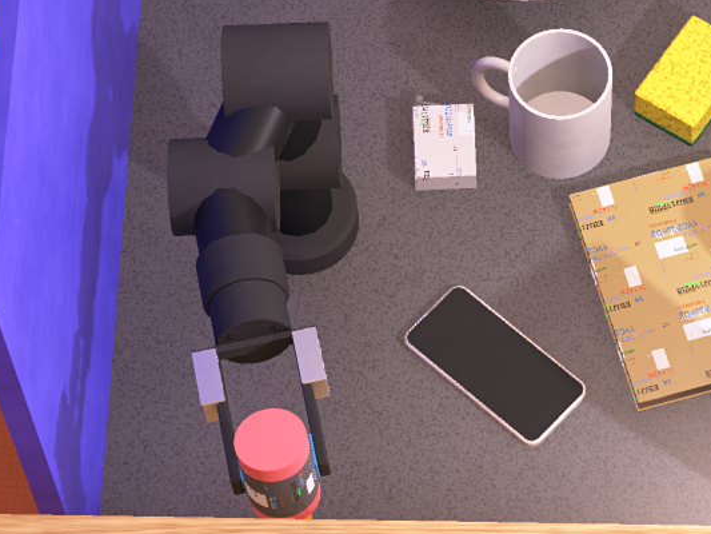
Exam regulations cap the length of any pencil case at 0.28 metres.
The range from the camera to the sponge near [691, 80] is 2.77 metres.
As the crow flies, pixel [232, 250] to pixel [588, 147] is 0.41 metres.
